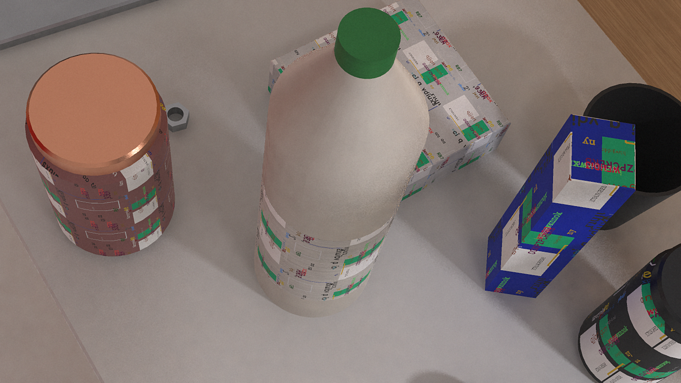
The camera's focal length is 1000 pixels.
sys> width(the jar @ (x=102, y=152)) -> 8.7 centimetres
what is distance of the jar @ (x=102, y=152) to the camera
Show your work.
Actual size = 8.7 cm (as stated)
Edges: (41, 178), (168, 129)
Size in the image = sqrt((168 - 41)^2 + (178 - 129)^2) = 136 px
Depth = focal length * actual size / size in the image = 1000 * 8.7 / 136 = 64.0 cm
